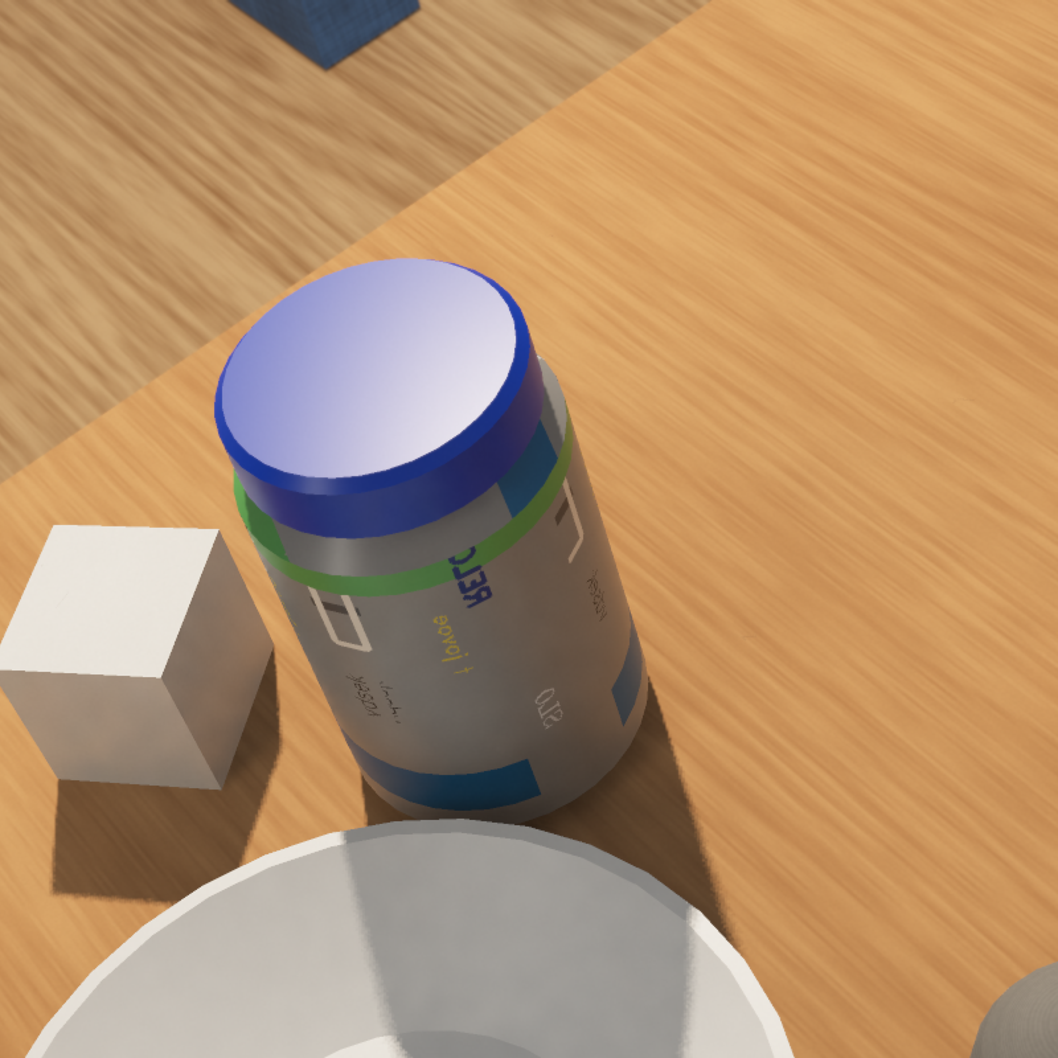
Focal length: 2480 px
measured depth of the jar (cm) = 41.4
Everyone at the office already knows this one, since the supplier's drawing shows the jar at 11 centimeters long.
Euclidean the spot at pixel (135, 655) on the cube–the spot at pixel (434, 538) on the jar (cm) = 9
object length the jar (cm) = 11
